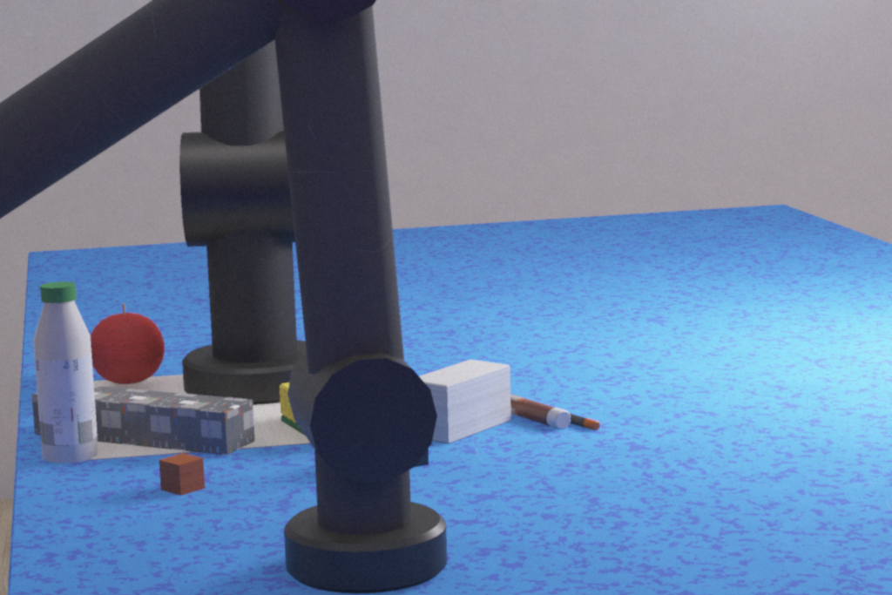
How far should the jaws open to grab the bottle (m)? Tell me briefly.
Somewhere near 0.05 metres.

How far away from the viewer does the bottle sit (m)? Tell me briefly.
1.64 metres, roughly.

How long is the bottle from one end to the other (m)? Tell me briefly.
Somewhere around 0.16 metres.

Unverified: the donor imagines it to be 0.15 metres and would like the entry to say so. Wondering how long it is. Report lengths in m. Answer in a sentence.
My estimate is 0.16 metres.

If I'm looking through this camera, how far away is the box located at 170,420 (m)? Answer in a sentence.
The depth is 1.68 metres.

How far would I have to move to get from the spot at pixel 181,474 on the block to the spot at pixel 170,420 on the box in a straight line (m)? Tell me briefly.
~0.14 metres

